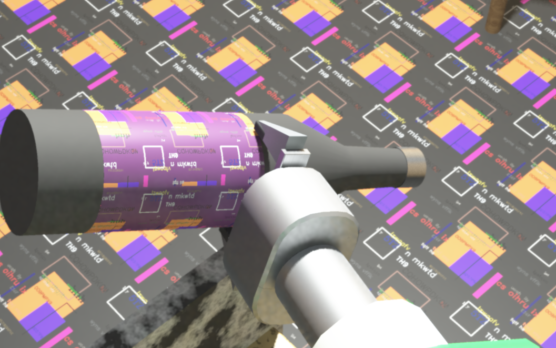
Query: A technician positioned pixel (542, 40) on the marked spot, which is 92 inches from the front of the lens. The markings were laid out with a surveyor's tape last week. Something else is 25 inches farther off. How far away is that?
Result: 117 inches
